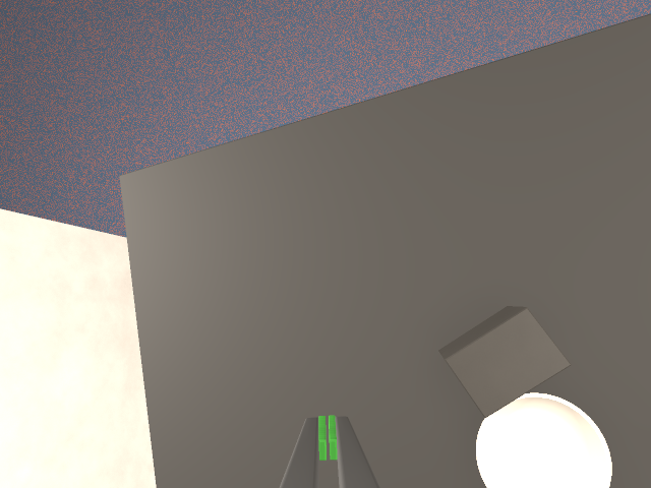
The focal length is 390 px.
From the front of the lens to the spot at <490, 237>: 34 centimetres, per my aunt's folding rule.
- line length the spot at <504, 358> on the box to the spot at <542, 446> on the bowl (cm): 10
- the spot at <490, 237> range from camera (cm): 34
